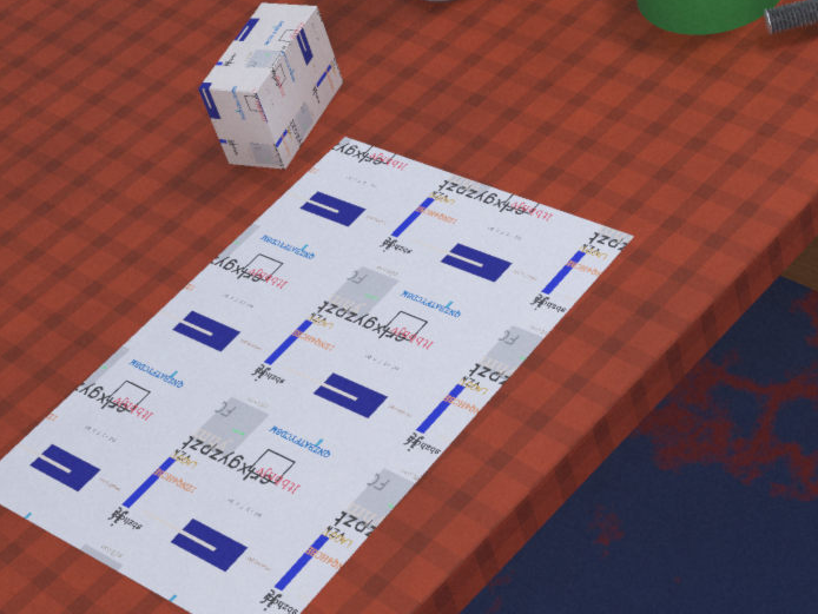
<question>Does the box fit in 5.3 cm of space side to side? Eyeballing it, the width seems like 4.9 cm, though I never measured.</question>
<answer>No</answer>
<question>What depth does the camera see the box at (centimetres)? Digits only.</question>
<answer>105.4</answer>
